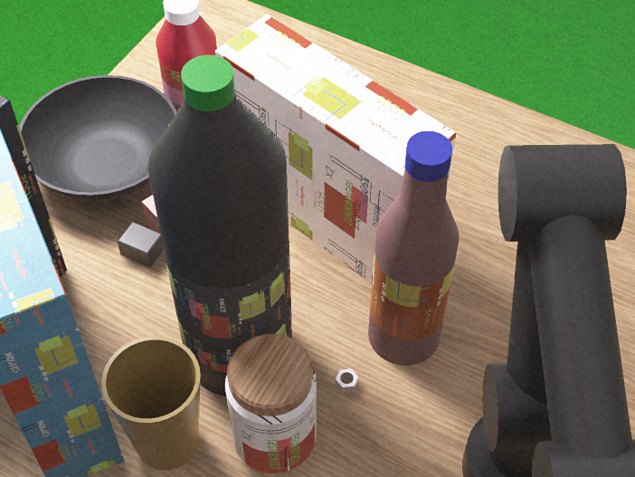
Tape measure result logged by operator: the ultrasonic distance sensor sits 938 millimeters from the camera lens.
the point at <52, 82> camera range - 2179 millimeters
